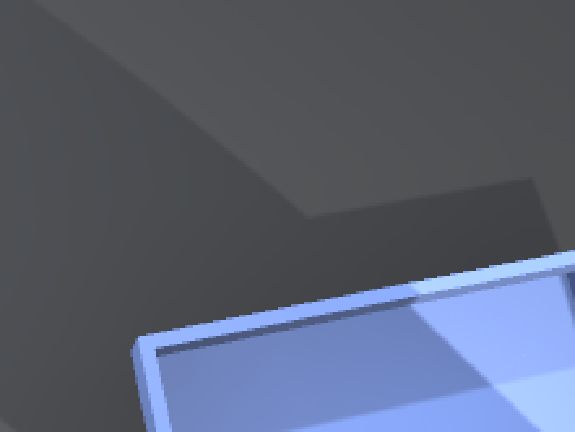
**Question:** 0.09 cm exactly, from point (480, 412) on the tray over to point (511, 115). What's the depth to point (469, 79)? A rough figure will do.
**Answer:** 0.21 m

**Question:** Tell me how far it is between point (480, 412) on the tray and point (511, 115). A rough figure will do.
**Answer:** It looks closer to 0.09 m, so I'd double-check that 0.09 cm.

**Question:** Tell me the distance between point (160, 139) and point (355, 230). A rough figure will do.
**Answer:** 0.06 m

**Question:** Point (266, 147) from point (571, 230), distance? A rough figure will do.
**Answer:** 0.09 m

